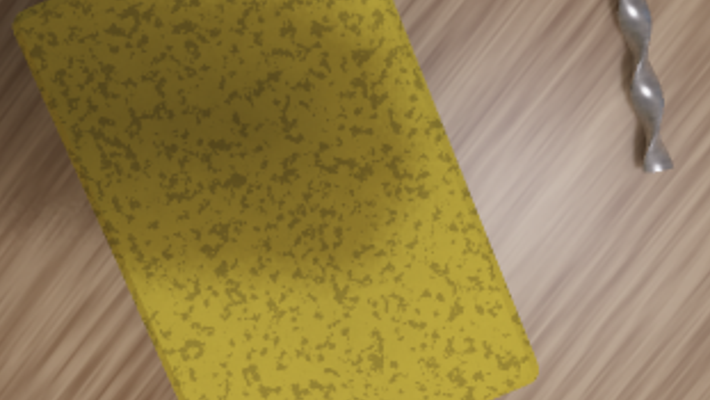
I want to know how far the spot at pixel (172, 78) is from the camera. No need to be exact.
The spot at pixel (172, 78) sits 20 cm from the camera.

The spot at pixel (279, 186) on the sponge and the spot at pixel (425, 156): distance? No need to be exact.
The vector from the spot at pixel (279, 186) on the sponge to the spot at pixel (425, 156) has a length of 3 cm.

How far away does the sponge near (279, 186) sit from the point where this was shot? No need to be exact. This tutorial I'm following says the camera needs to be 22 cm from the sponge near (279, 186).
The sponge near (279, 186) has a depth from the camera of 21 cm.

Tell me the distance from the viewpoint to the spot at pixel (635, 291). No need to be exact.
The spot at pixel (635, 291) is at a depth of 25 cm.

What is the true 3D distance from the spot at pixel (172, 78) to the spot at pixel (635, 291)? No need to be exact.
In the real scene, the spot at pixel (172, 78) and the spot at pixel (635, 291) are separated by 12 cm, point to point.

